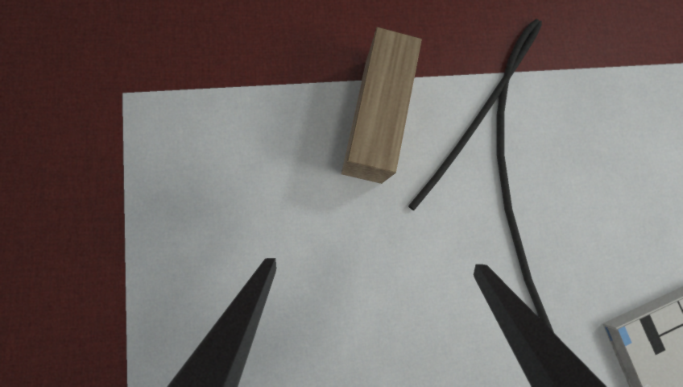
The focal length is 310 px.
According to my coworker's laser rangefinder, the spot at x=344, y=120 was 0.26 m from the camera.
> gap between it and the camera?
0.26 m
